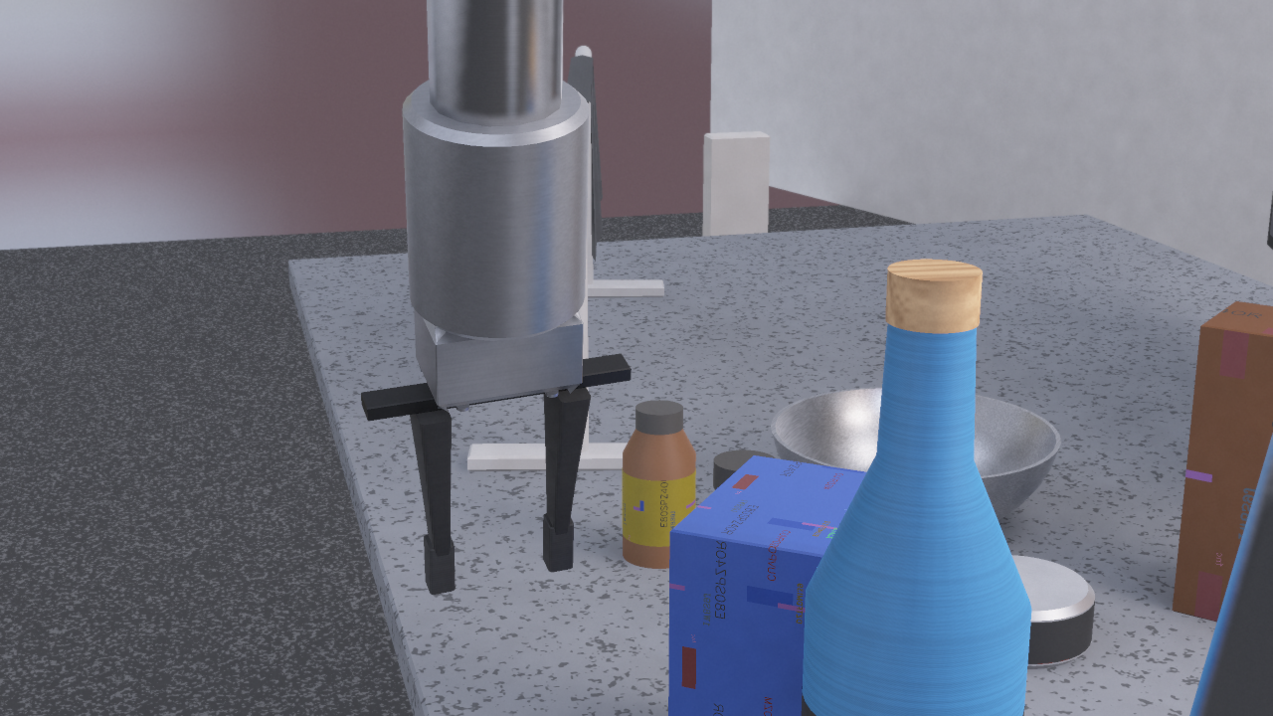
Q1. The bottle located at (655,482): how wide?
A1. 4.5 centimeters.

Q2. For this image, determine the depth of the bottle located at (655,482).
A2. 103.9 centimeters.

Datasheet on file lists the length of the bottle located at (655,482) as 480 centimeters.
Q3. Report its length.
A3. Roughly 10.6 centimeters. The 480 centimeters figure must have the wrong number or unit.

